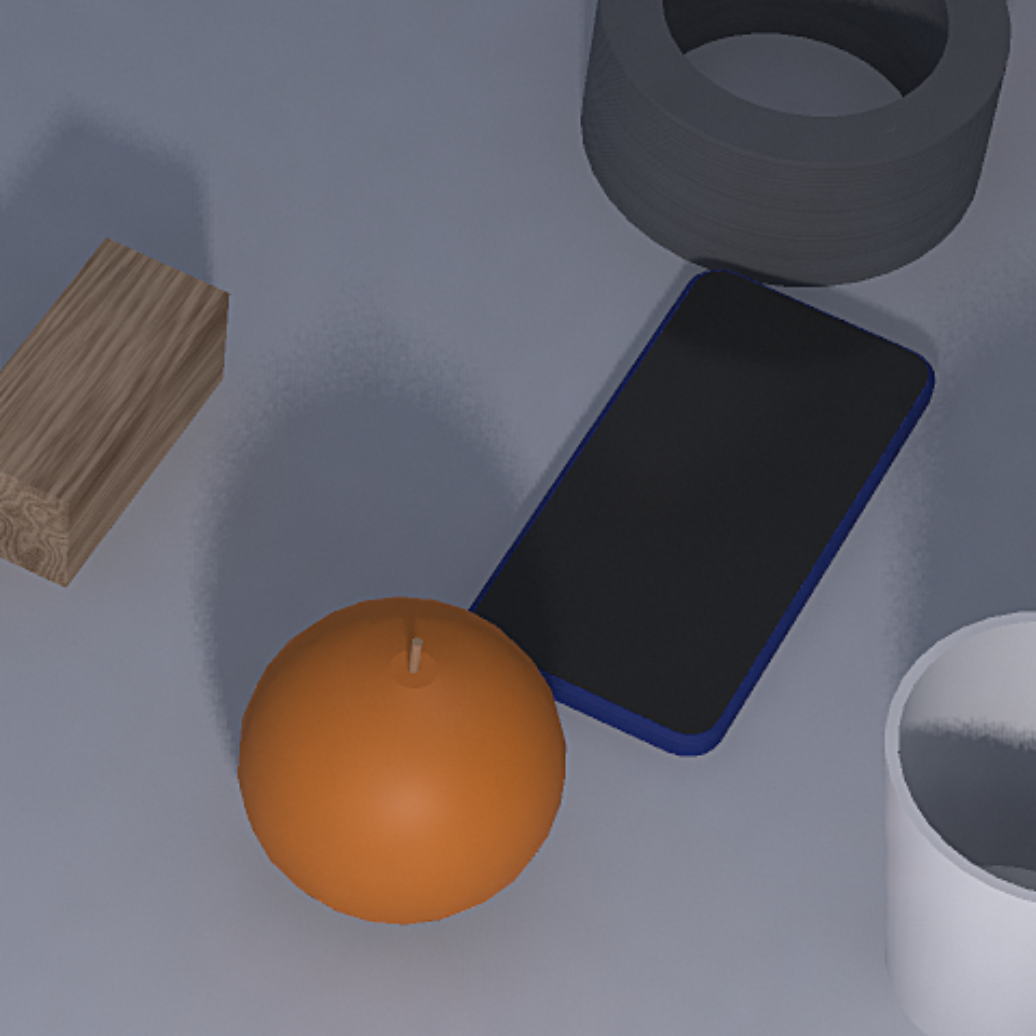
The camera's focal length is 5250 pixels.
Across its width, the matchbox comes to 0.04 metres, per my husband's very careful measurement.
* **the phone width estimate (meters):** 0.07
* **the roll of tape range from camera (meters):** 1.34
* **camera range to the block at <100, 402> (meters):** 1.28
